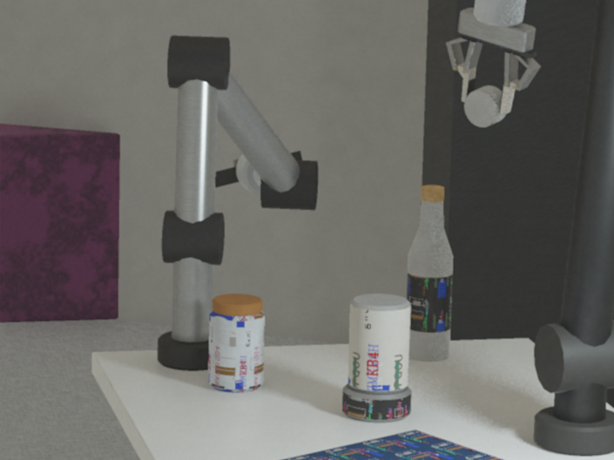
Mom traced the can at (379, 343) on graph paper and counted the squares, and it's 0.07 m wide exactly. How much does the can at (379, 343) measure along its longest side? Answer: 0.12 m end to end.
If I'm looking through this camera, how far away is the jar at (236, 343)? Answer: The depth is 3.25 m.
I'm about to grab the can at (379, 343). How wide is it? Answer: 0.07 m wide.
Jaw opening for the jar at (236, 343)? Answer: 0.07 m wide.
